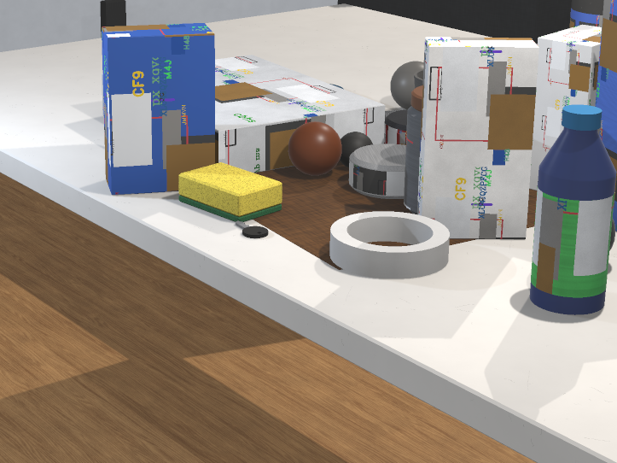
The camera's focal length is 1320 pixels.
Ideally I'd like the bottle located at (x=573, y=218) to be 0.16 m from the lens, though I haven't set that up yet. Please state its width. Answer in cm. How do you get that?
Distance from the camera ≈ 104.6 cm
Opposite edges: (536, 206), (612, 212)
Span in pixels = √((612 - 536)² + (212 - 206)²) = 76 px
Real span = distance from the camera · span in pixels / focal length = 104.6 · 76 / 1320 = 6.0 cm
